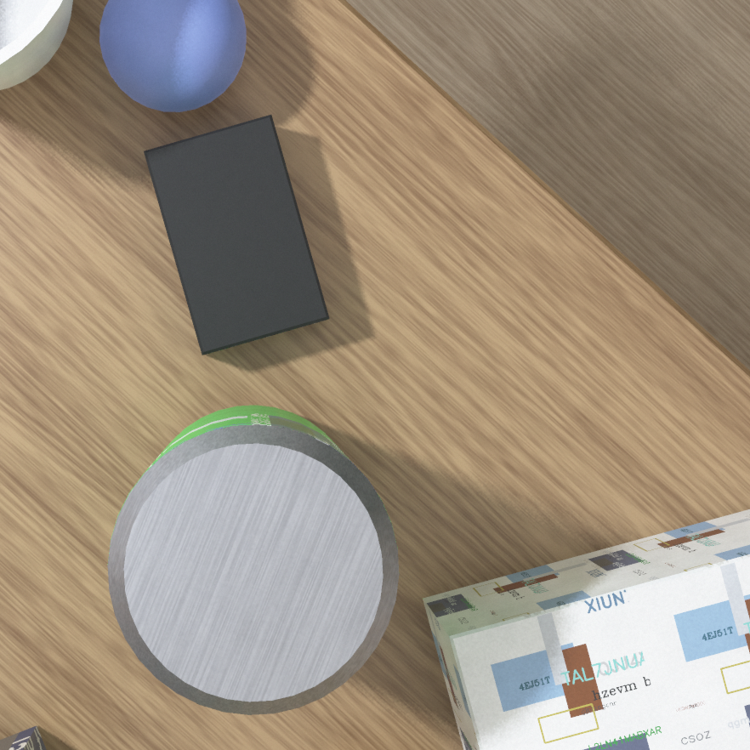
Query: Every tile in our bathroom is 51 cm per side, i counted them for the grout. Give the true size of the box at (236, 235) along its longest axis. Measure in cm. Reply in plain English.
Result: Along its longest axis, the box at (236, 235) measures 6.2 centimetres.
